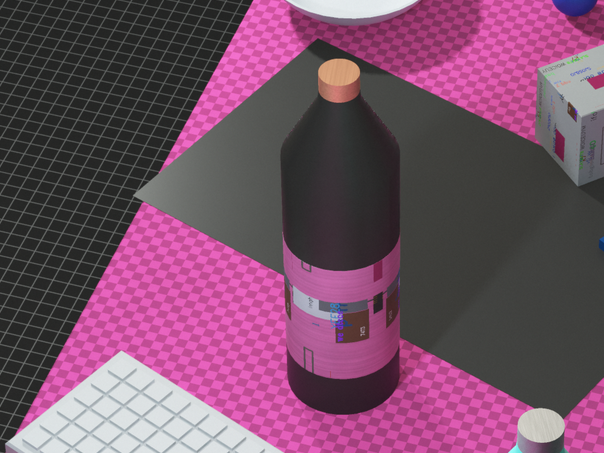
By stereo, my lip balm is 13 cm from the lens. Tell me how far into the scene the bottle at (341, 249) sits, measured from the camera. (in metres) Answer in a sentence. The camera depth at the bottle at (341, 249) is 2.36 meters.
